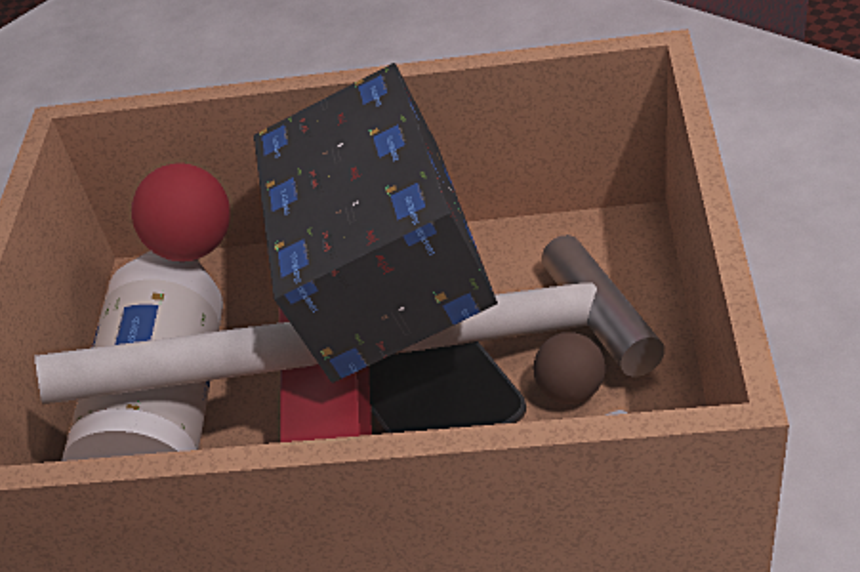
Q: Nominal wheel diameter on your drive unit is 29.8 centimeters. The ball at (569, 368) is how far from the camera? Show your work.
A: True size ≈ 3.8 cm
Edge pixels: (544, 393), (594, 343)
Apparent size = √((594 − 544)² + (393 − 343)²) = 71 px
Focal length ≈ 1190 px
Depth = focal length × true size ÷ apparent size = 1190 × 3.8 ÷ 71 = 63.7 cm
